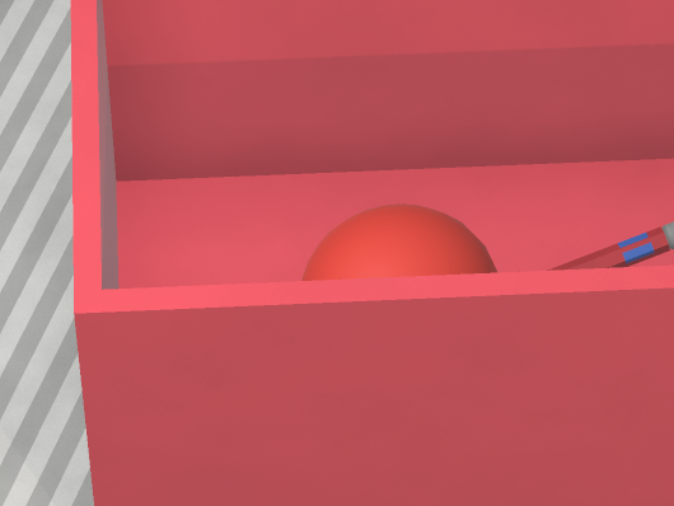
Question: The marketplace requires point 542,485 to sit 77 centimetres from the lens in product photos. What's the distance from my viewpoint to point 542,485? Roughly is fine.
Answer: Depth: 95 centimetres.

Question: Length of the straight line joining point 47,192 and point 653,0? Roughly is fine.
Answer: My estimate is 27 centimetres.

